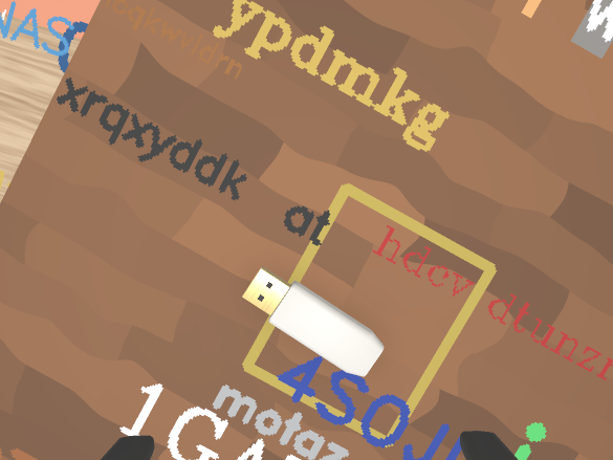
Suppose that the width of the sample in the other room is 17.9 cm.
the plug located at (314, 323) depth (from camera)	17.6 cm
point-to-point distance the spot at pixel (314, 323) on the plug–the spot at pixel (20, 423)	11.4 cm
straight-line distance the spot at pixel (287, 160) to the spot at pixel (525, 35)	9 cm
